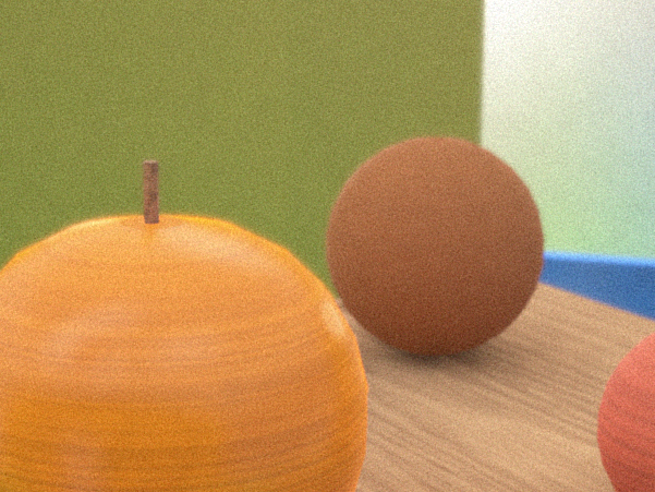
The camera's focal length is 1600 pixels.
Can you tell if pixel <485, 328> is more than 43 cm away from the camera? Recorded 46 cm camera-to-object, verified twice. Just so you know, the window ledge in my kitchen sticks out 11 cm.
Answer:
Yes.
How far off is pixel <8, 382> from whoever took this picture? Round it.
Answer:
28 cm.
